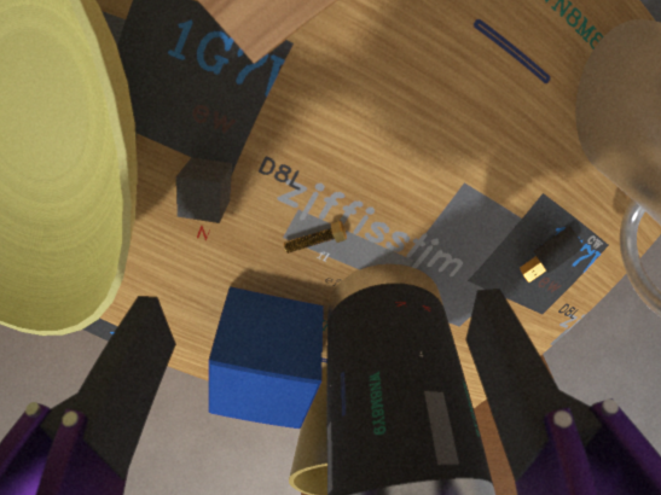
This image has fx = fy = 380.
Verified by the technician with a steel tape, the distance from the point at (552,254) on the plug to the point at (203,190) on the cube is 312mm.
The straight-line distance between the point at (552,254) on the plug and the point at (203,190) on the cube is 312mm.
